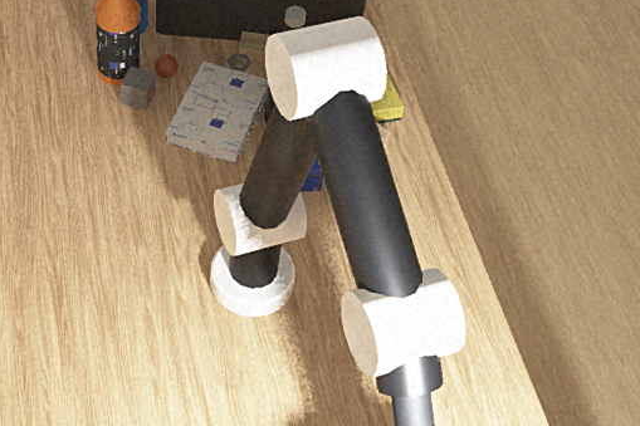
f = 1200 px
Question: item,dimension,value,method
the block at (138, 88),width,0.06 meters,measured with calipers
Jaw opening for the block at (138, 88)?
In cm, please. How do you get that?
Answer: Physical size ≈ 6.0 cm (from the question)
No estimate is needed, so the answer is 6.0 cm.
